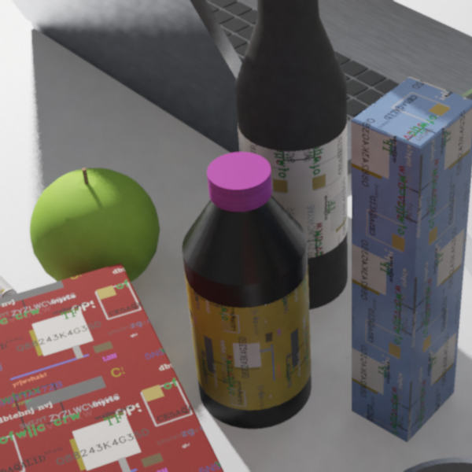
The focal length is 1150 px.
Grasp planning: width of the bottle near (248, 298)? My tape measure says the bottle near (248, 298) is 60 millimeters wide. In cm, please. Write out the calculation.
Physical size ≈ 6.0 cm (given)
No estimate is needed, so the answer is 6.0 cm.
